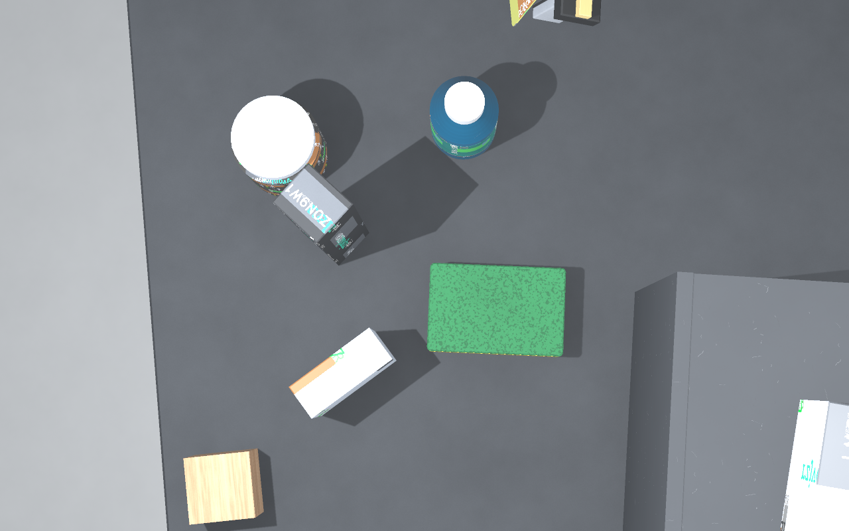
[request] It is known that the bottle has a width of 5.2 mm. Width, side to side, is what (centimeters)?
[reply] 5.2 mm can't be right. It looks like about 5.2 centimeters.
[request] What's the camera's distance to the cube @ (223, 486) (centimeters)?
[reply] 111.6 centimeters
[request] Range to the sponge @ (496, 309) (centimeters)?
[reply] 114.3 centimeters
